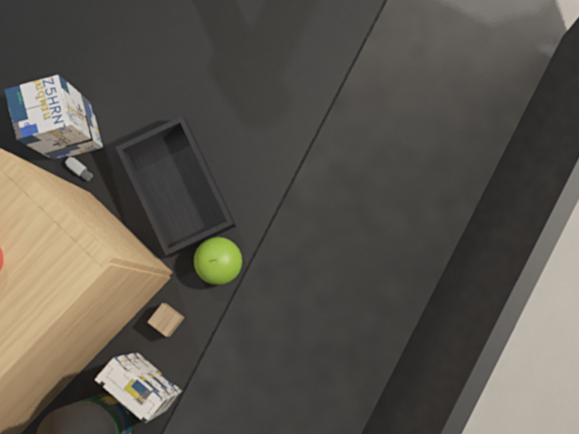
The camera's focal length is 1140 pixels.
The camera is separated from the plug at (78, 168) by 1.7m.
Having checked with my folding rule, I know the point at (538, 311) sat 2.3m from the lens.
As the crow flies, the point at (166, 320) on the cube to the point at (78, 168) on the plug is 0.26m.
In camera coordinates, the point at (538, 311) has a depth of 2.3m.
